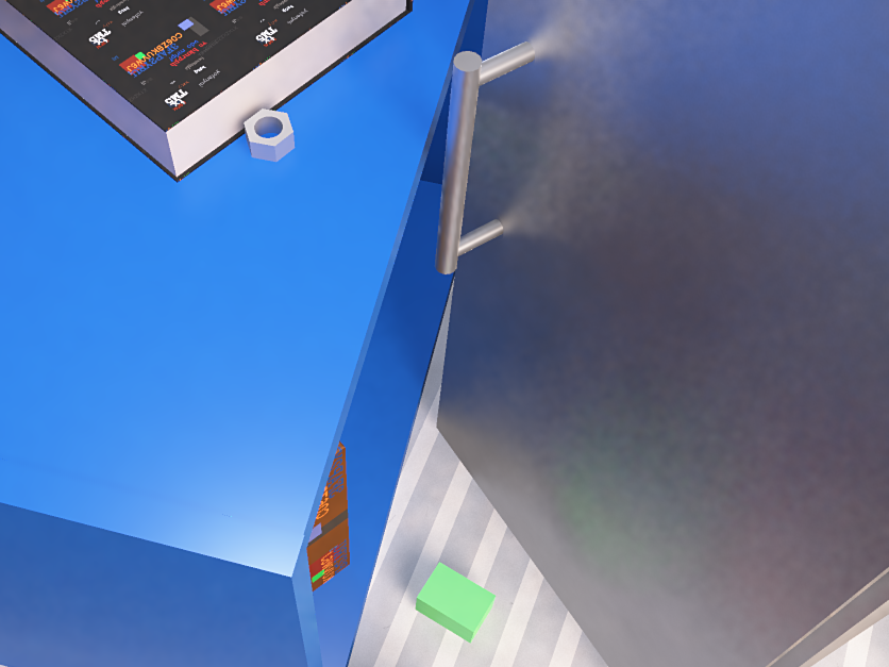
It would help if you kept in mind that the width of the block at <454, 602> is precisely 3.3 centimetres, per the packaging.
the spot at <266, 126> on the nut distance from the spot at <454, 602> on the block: 26.5 centimetres
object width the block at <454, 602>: 3.3 centimetres
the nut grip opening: 1.6 centimetres
